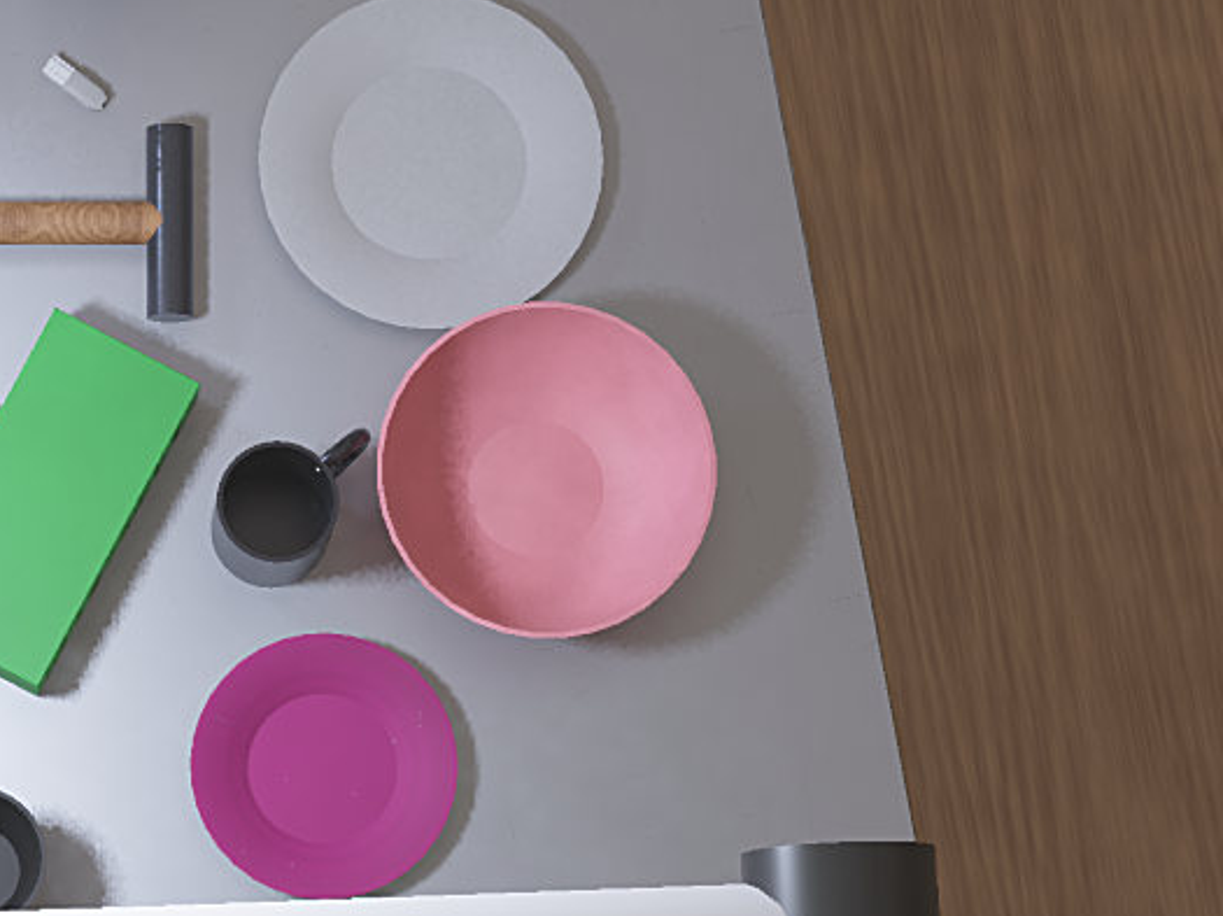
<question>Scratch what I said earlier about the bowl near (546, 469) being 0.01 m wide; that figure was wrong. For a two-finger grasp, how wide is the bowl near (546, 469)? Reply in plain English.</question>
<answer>The width across the bowl near (546, 469) works out to 0.19 m.</answer>
